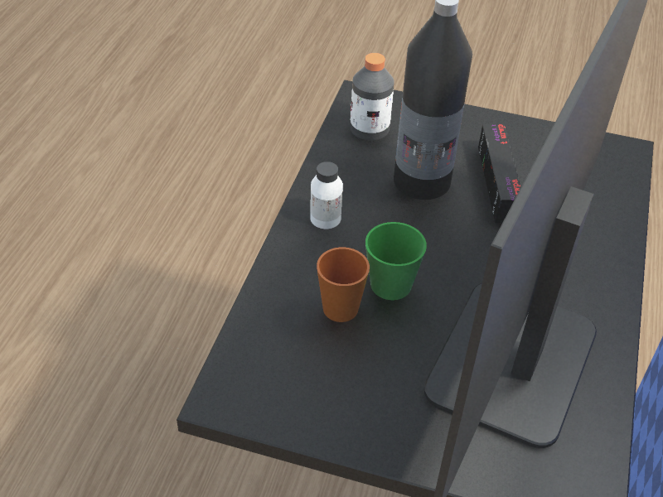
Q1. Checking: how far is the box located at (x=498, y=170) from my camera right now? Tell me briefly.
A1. Around 133.3 cm.

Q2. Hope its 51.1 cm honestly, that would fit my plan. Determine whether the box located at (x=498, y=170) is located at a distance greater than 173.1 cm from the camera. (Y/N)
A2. N

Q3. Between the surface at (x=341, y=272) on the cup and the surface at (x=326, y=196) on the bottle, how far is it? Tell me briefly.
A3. About 12.8 cm, straight-line.

